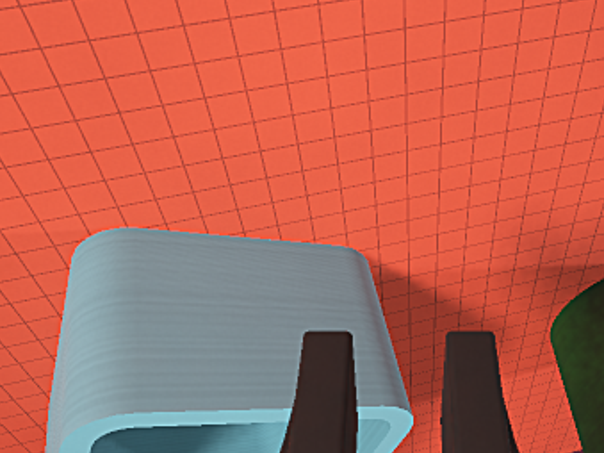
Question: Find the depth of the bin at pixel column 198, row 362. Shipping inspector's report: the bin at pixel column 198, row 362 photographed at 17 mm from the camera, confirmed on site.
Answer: Roughly 16.7 centimeters. The 17 mm figure must have the wrong number or unit.

